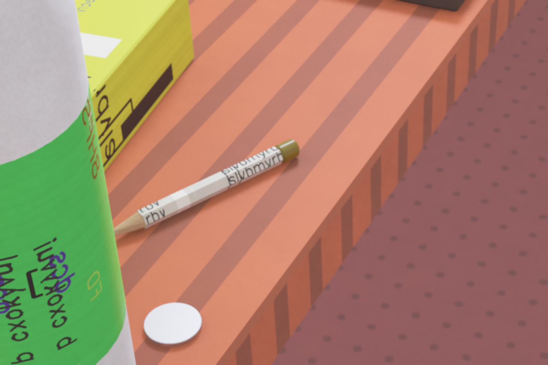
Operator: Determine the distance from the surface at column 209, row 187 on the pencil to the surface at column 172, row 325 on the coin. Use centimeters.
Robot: 6.7 cm
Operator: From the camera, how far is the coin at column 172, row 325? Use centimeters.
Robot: 40.5 cm
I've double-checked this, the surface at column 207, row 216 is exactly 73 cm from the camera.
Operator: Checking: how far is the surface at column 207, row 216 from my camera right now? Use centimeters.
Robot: 73 cm
